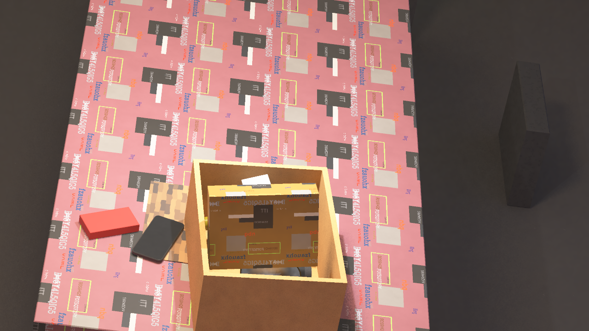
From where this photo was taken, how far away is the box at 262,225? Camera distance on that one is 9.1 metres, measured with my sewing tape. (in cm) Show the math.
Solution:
Distance ~ 910.0 cm (from the question)
So the depth is 910.0 cm.
